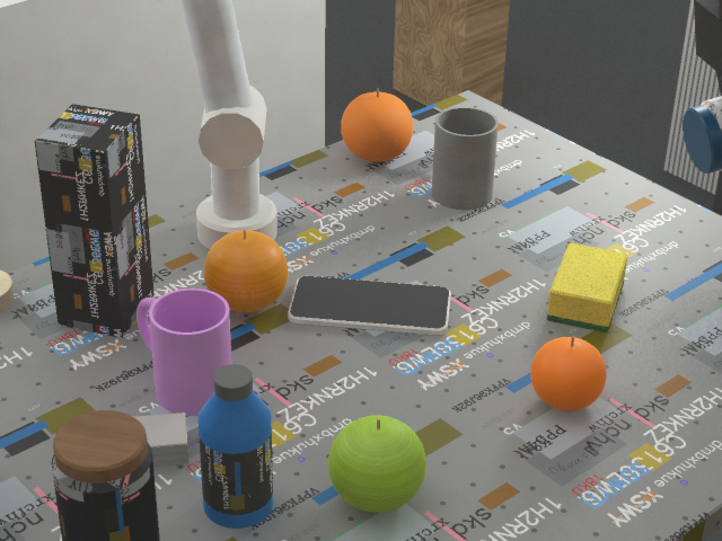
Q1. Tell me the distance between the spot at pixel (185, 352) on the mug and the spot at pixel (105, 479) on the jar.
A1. About 235 mm, straight-line.

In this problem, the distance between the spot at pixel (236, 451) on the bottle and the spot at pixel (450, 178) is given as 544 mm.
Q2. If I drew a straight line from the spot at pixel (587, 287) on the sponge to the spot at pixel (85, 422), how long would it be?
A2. It comes to 550 mm.

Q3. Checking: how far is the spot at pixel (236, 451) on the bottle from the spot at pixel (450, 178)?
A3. I get 544 mm.

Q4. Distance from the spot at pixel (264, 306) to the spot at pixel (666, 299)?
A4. I get 406 mm.

